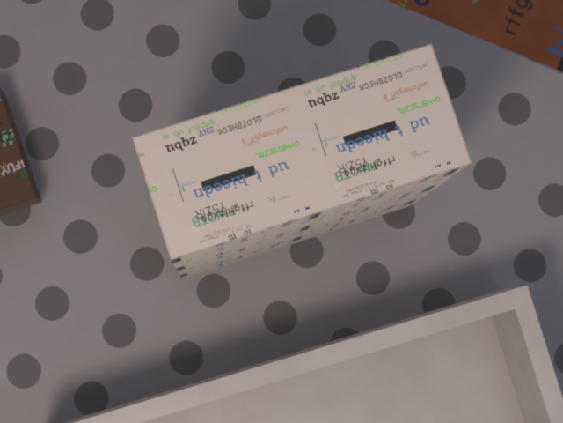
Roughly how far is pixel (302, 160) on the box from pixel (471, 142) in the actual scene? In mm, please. Straight line: 243 millimetres.
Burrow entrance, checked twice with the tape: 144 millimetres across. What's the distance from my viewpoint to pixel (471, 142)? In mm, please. About 861 millimetres.
